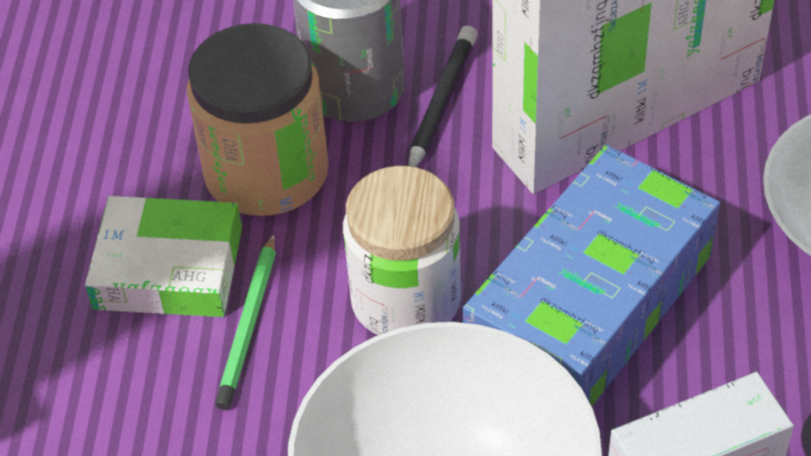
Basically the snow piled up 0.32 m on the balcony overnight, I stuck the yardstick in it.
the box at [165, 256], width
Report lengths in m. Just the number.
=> 0.093
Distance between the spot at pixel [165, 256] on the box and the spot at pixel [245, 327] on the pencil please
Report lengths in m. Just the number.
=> 0.073
